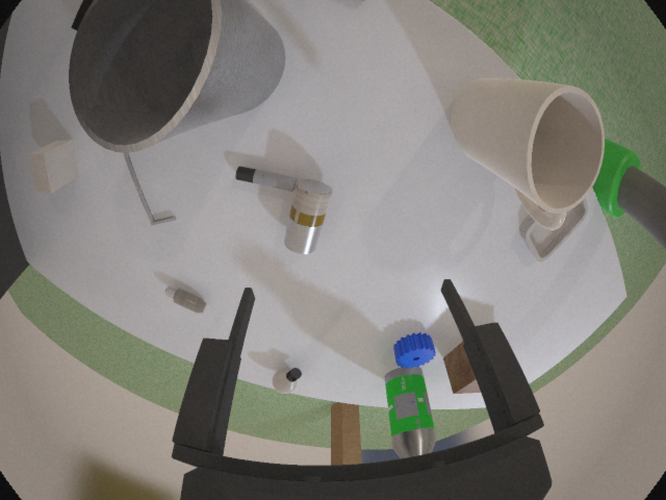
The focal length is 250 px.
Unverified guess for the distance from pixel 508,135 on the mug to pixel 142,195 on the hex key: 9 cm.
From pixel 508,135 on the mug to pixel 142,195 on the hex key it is 27 cm.
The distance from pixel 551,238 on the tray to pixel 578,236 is 6 cm.
